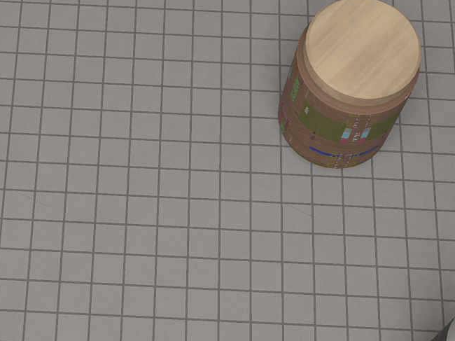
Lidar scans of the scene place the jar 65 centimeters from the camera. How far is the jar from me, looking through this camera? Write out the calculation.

Depth ≈ 65.0 cm (from the question)
So the depth is 65.0 cm.
